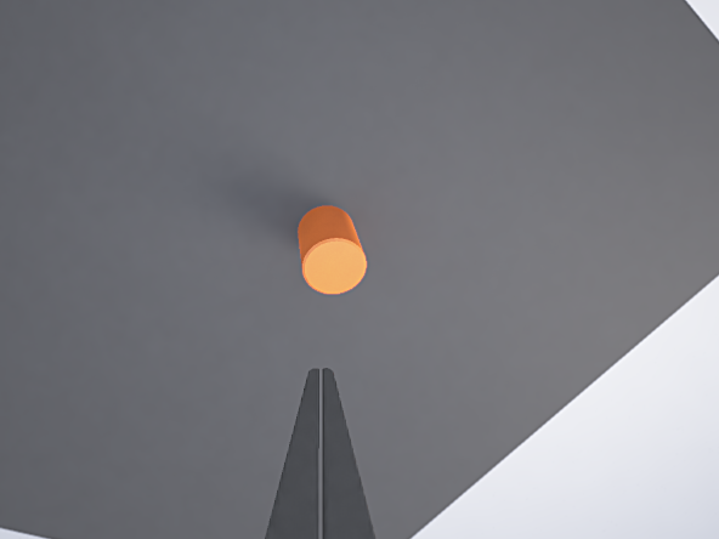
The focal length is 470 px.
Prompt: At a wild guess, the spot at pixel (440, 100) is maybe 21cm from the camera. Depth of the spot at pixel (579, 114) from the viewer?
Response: Estimated at 26.7cm.

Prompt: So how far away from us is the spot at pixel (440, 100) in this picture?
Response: About 24.9cm from the camera.

